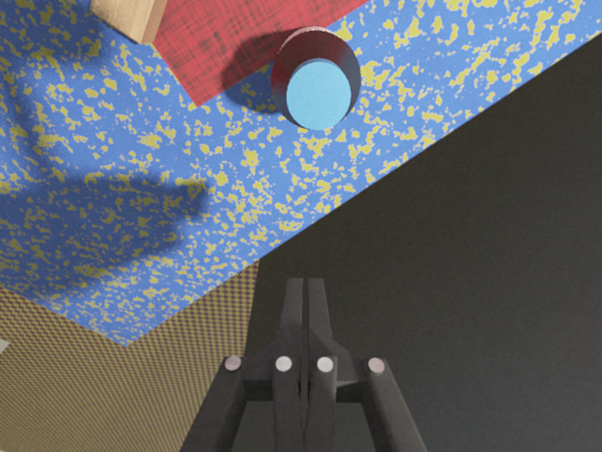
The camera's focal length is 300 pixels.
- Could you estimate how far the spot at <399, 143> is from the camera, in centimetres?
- The camera is 26 cm from the spot at <399, 143>.
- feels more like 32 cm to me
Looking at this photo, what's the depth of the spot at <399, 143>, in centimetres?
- Around 26 cm.
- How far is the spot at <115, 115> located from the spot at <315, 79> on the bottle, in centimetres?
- The distance is about 19 cm.
